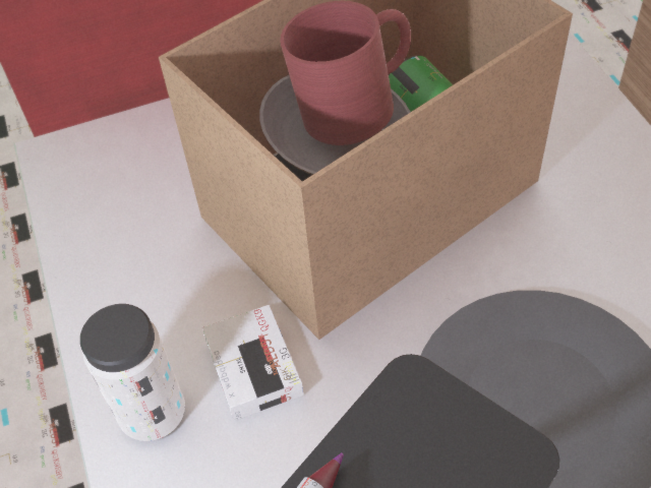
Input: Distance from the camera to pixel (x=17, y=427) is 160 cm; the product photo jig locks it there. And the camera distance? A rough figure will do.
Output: In camera coordinates, pixel (x=17, y=427) has a depth of 160 cm.
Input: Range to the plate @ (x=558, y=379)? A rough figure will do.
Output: The z-distance from the camera to the plate @ (x=558, y=379) is 79 cm.
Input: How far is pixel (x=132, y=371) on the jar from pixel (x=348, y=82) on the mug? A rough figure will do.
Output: The Euclidean distance from pixel (x=132, y=371) on the jar to pixel (x=348, y=82) on the mug measures 29 cm.
